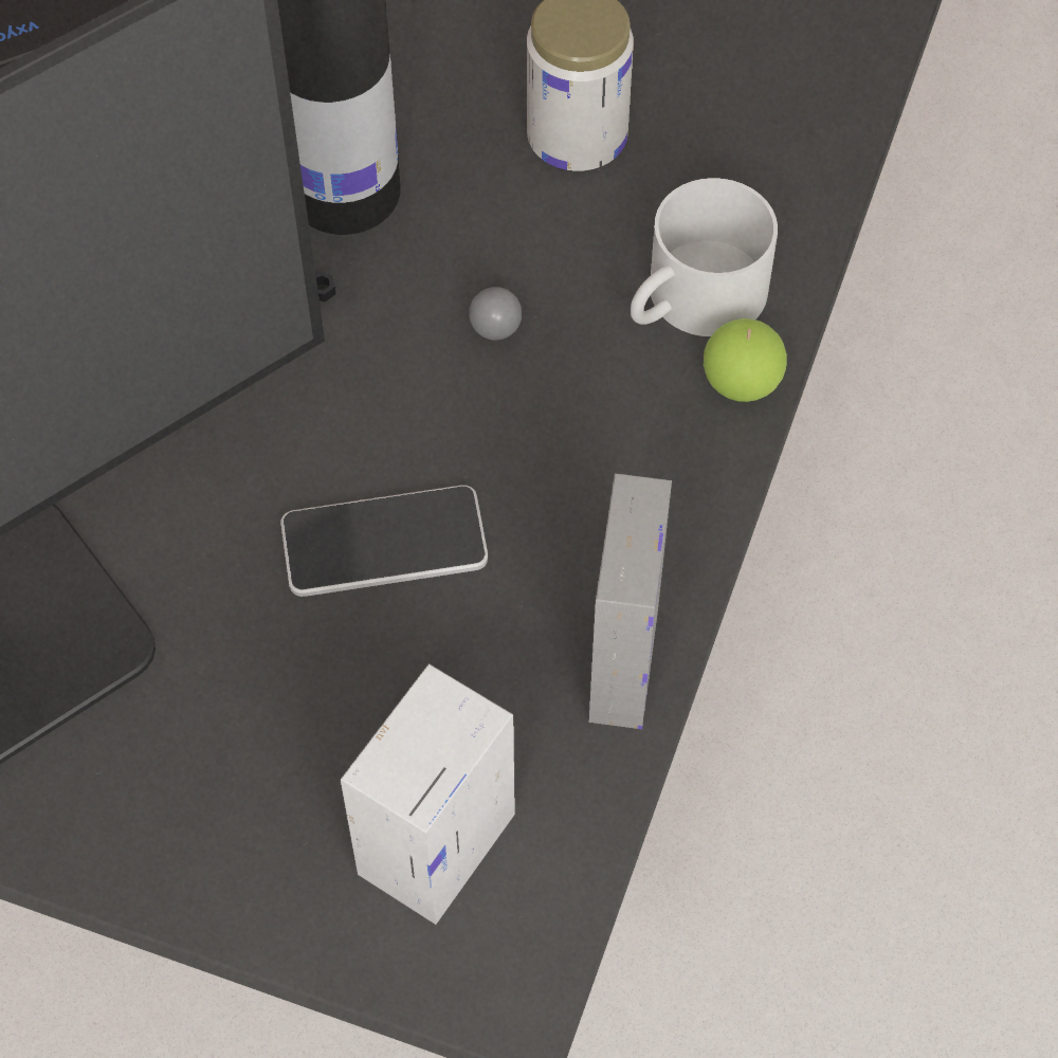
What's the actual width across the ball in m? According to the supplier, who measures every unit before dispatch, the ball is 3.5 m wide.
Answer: It looks closer to 0.04 m, so I'd double-check that 3.5 m.
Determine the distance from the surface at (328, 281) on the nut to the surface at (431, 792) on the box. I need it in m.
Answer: 0.52 m.
